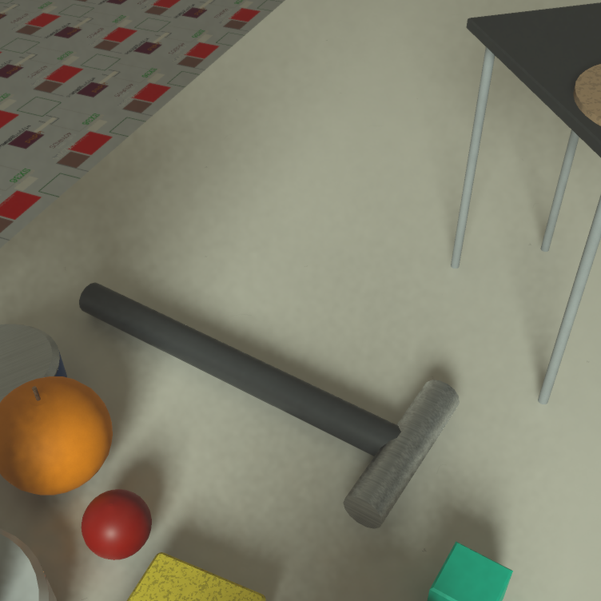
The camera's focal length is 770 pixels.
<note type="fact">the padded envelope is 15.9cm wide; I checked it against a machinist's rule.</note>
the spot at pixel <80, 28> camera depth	302.6cm
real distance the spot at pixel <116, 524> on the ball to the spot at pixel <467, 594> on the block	19.5cm
